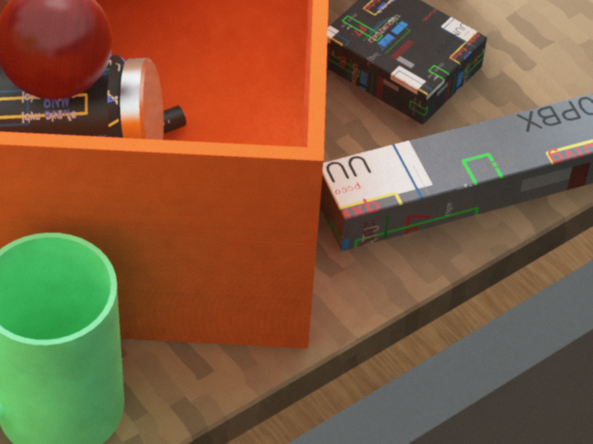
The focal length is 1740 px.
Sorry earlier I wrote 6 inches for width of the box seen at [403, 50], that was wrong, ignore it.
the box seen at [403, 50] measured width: 3.6 inches
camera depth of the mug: 35.6 inches
